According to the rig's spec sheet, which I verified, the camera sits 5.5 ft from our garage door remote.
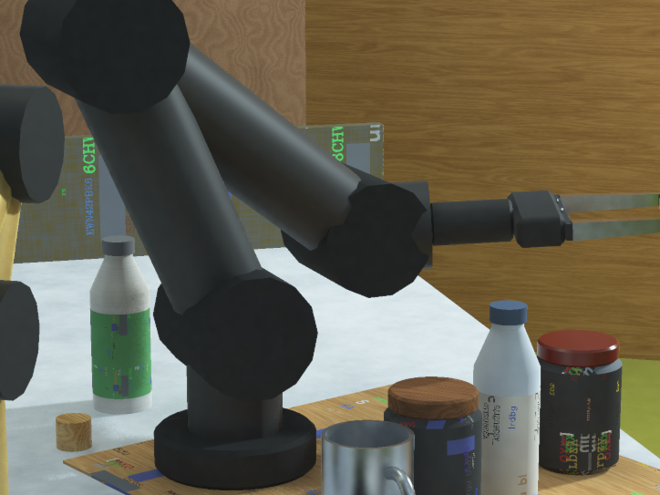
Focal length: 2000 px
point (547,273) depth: 14.4 ft.
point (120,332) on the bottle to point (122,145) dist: 1 ft.
